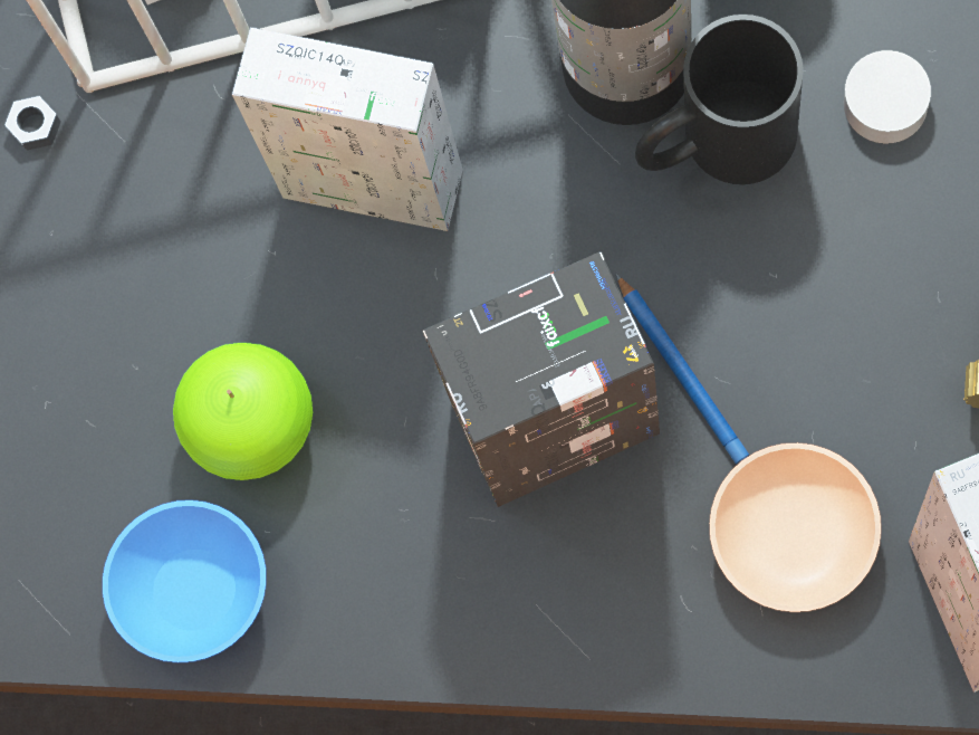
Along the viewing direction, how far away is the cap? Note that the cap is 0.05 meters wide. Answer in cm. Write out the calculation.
Real span = 5.0 cm (given)
Edge pixels: (846, 90), (928, 104)
Apparent span = √((928 - 846)² + (104 - 90)²) = 83 px
Focal length ≈ 2690 px
Depth = focal length × real span / apparent span = 2690 × 5.0 / 83 = 162.0 cm
